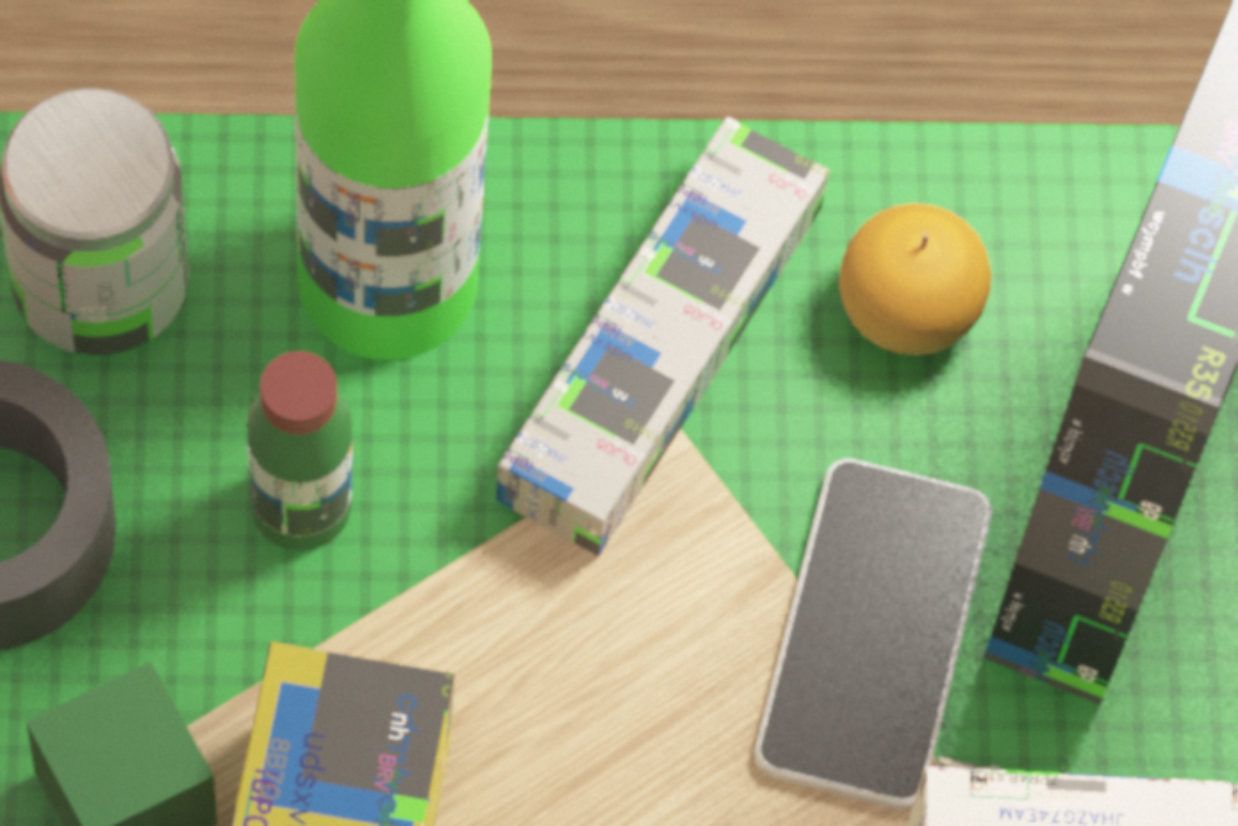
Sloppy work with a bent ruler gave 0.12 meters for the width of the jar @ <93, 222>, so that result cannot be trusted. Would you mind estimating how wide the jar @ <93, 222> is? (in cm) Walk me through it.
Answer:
Distance ≈ 186.8 cm
Opposite edges: (2, 228), (184, 215)
Size in the image = sqrt((184 - 2)^2 + (228 - 215)^2) = 182 px
Focal length ≈ 4620 px
Physical size = distance * size in the image / focal length = 186.8 * 182 / 4620 = 7.4 cm
